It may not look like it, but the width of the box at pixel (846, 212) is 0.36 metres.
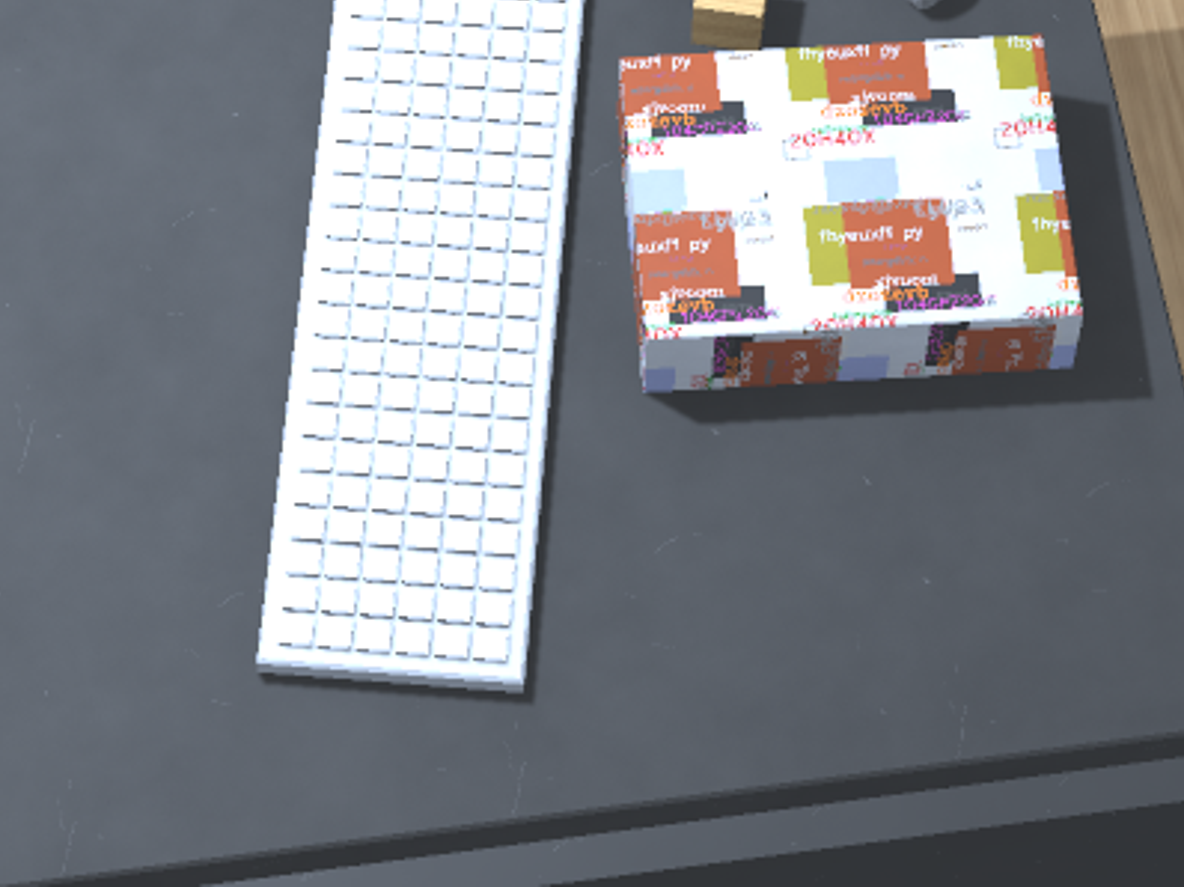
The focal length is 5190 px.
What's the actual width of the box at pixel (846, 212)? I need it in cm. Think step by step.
Actual span = 36.0 cm (as stated)
There's nothing to calculate: the width is 36.0 cm.
